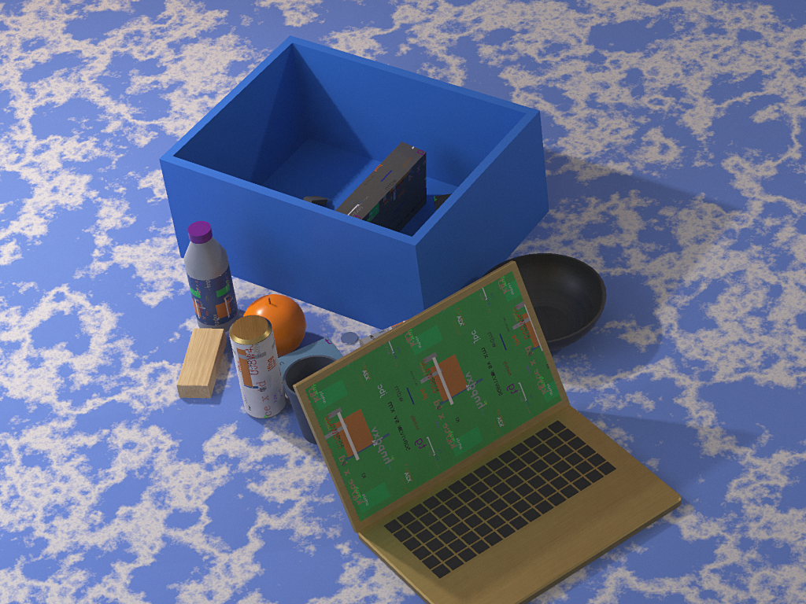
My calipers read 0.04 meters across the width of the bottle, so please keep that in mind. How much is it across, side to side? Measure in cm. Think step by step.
Physical size = 4.0 cm (your figure)
So the width is 4.0 cm.
